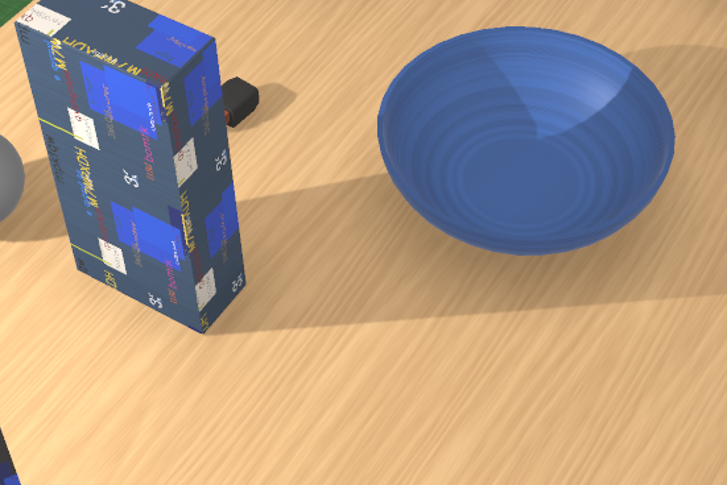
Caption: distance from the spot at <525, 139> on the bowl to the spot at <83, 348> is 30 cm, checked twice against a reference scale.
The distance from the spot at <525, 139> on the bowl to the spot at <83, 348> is 30 cm.
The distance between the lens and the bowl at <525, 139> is 92.2 cm.
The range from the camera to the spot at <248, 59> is 97.9 cm.
